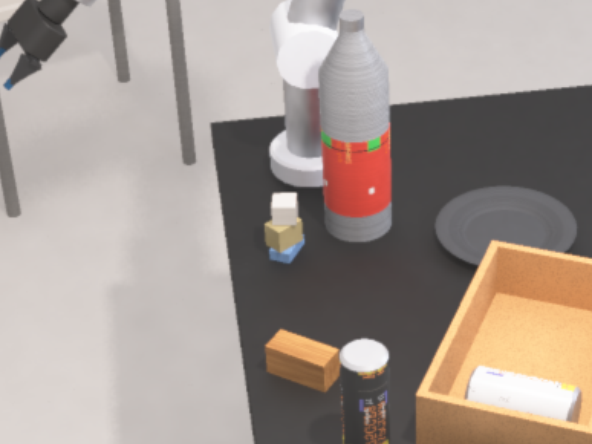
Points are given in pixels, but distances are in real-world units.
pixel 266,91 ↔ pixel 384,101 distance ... 5.4 feet
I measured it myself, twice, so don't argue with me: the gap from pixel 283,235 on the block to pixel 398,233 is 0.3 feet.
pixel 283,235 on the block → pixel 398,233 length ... 0.3 feet
